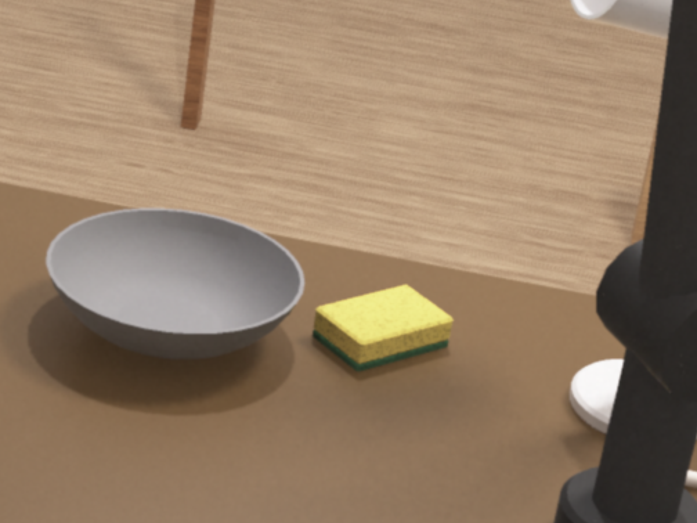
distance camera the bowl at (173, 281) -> 1.56 m
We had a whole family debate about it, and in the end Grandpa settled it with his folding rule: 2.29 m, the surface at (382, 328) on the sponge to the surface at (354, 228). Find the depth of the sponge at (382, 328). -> 1.5 m
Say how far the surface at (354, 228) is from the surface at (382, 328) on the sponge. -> 2.29 m
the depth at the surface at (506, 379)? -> 1.52 m
